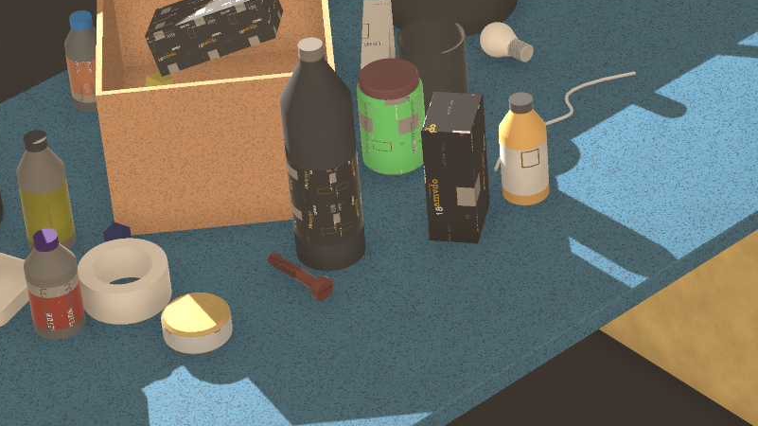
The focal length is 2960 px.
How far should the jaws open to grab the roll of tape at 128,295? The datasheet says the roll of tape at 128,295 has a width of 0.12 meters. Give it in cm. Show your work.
Physical span = 12.0 cm (from the question)
No estimate is needed, so the answer is 12.0 cm.
